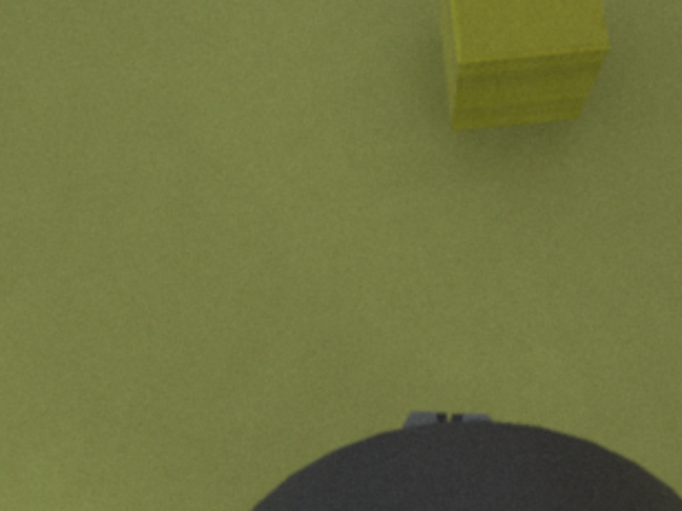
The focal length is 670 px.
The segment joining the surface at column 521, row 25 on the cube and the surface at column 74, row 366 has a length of 15.8 cm.
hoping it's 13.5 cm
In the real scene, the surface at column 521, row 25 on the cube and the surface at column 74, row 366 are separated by 15.8 cm, point to point.
